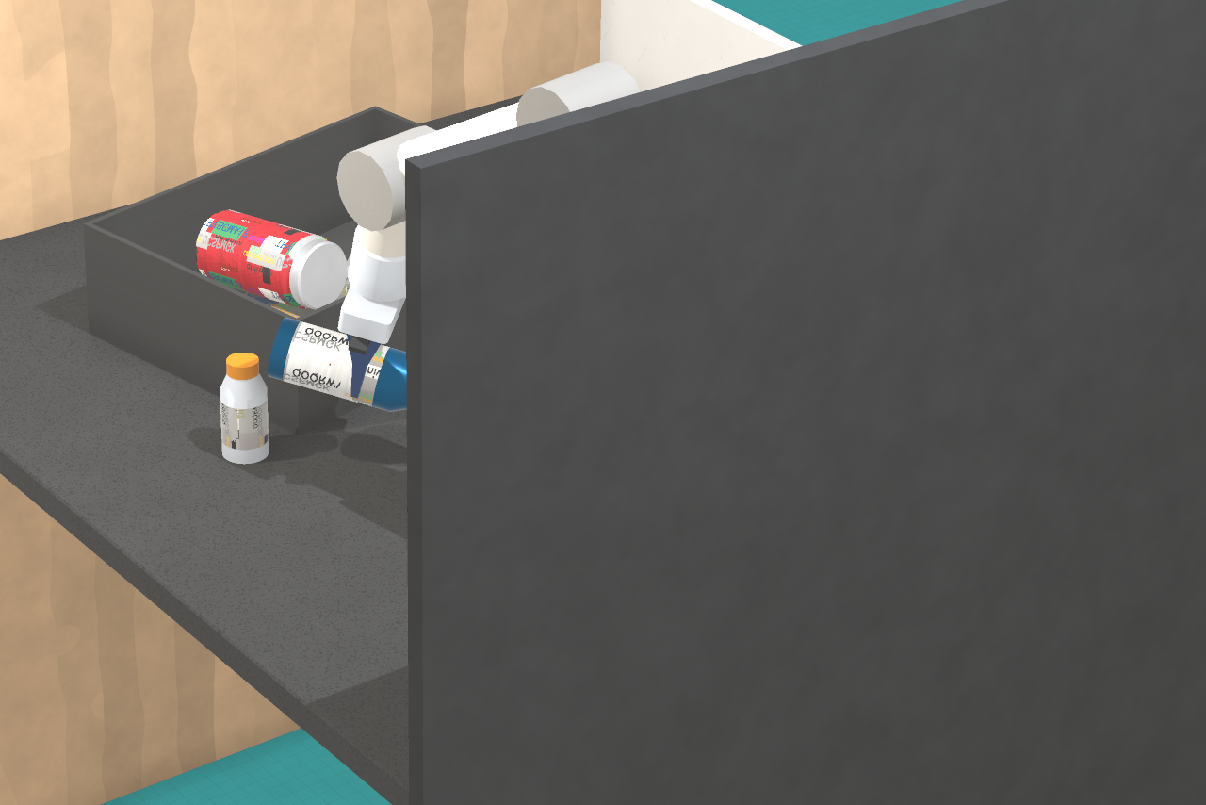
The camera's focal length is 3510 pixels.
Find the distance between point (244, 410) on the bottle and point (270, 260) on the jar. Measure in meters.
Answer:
Around 0.17 m
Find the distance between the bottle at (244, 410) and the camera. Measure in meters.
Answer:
Around 3.23 m
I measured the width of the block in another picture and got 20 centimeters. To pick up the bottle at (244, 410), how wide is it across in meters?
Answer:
Around 0.04 m
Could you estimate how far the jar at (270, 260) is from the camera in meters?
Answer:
Around 3.32 m
